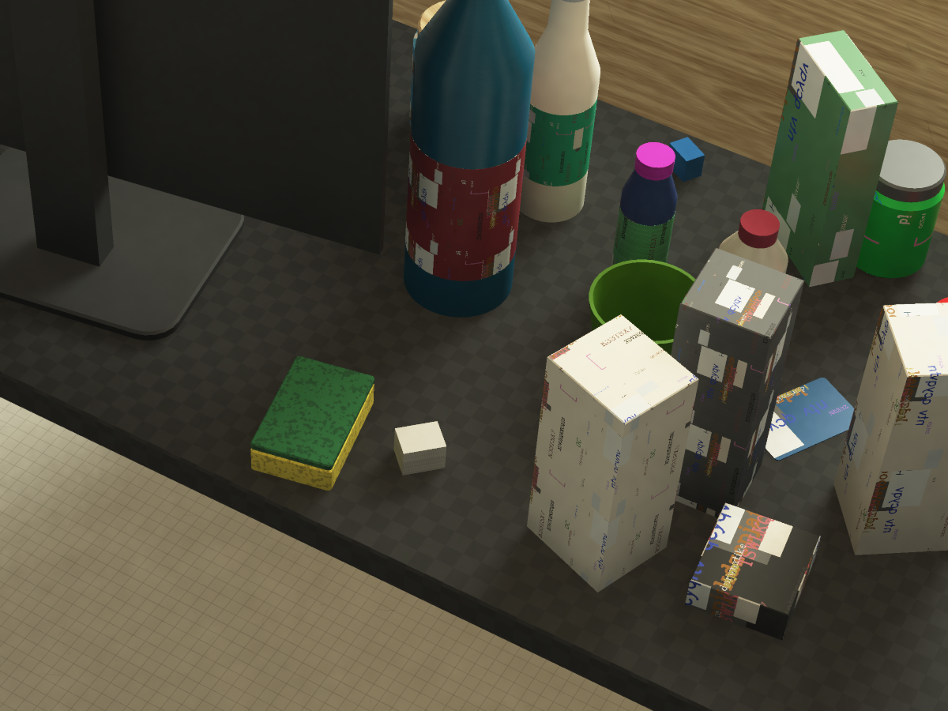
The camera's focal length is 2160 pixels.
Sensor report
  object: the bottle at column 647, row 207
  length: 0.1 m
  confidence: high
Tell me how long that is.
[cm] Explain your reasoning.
True span ≈ 10.0 cm (given)
Answer: 10.0 cm
